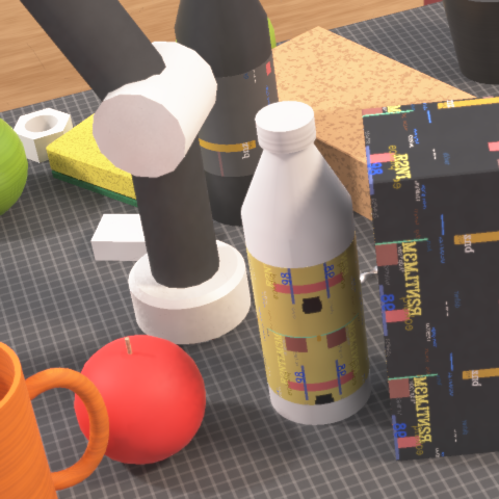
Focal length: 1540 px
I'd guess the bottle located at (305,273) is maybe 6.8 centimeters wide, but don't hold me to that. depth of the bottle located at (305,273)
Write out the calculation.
Real size ≈ 5.8 cm
Edges: (249, 269), (357, 257)
Size in the image = √((357 − 249)² + (269 − 257)²) = 109 px
Depth = focal length × real size / size in the image = 1540 × 5.8 / 109 = 81.9 cm
